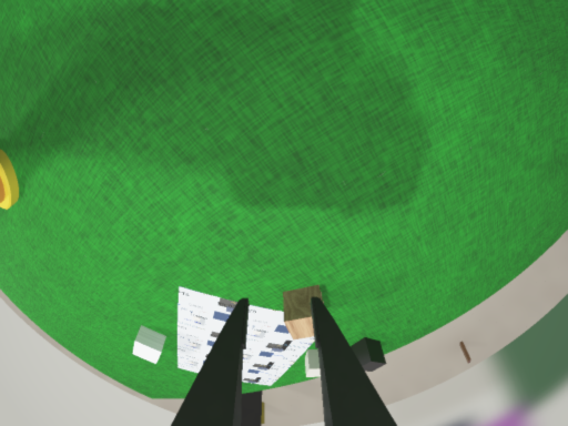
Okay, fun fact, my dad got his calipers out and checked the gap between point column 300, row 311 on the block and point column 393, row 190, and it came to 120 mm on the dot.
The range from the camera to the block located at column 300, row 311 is 189 mm.
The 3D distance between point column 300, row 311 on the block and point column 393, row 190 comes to 120 mm.
